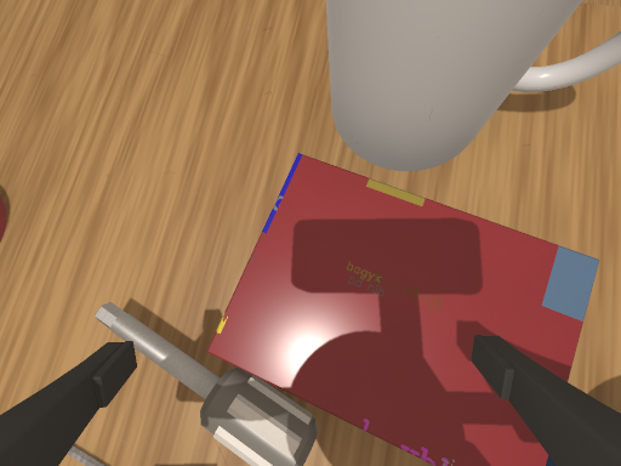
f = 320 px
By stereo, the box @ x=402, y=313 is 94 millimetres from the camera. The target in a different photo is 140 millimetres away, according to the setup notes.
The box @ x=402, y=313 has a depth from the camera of 94 millimetres.
